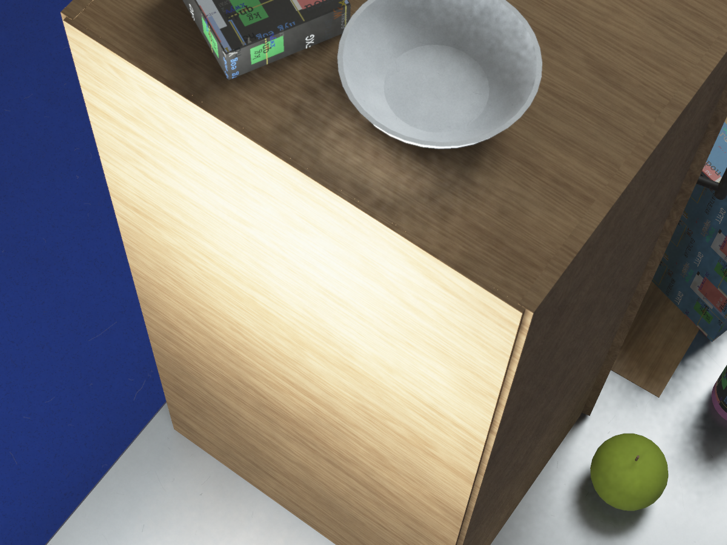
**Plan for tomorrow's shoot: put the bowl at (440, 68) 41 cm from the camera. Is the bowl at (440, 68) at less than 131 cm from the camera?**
yes

